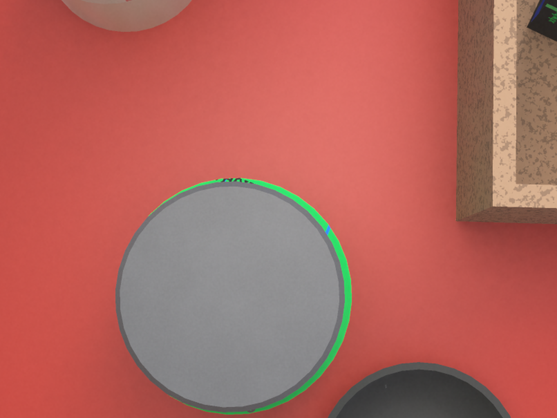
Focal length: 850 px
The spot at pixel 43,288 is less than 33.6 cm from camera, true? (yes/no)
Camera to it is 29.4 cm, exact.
yes

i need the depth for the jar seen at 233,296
22.1 cm

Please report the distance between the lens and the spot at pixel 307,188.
29.4 cm

